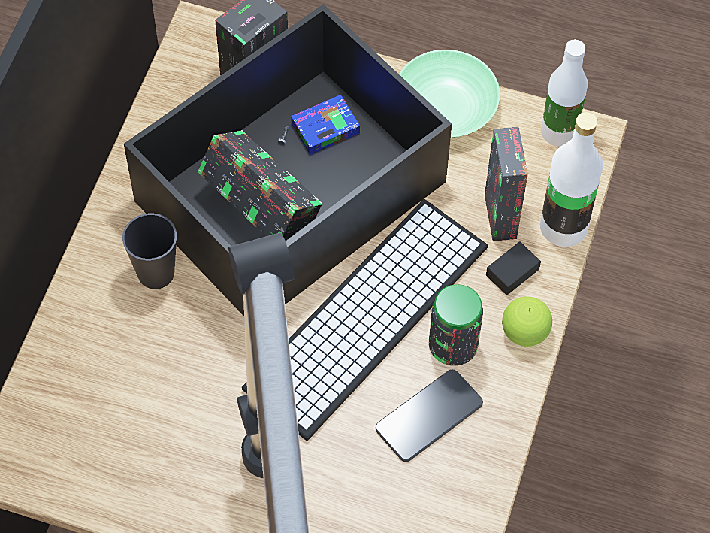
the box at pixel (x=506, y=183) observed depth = 273 centimeters.
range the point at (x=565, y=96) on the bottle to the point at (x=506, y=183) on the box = 21 centimeters.
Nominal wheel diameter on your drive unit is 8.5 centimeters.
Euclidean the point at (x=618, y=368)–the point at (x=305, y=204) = 108 centimeters.
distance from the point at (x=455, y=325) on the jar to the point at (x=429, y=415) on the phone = 16 centimeters.
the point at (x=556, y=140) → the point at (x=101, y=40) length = 75 centimeters.
